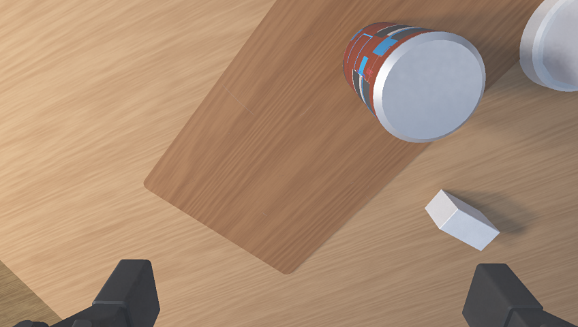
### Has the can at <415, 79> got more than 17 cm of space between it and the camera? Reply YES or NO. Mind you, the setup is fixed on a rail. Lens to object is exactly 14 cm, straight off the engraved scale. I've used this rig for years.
NO

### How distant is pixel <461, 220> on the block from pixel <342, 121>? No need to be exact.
About 11 cm

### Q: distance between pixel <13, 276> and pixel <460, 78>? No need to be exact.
About 133 cm

